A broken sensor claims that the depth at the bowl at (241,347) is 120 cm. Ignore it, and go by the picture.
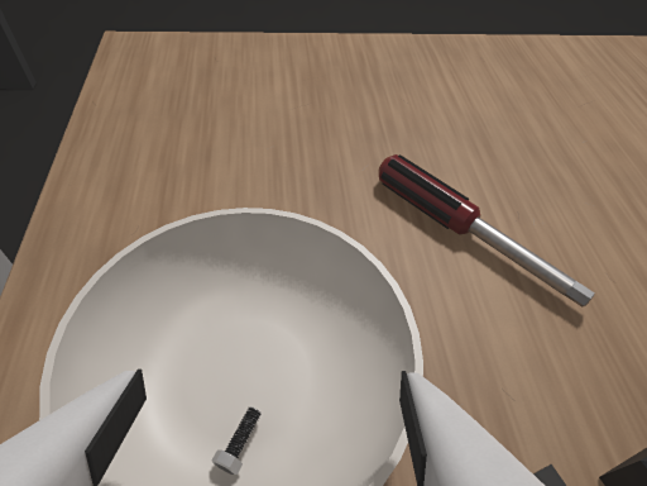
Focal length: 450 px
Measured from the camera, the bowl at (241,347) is 19.6 cm away.
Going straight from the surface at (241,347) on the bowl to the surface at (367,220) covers 9.9 cm.
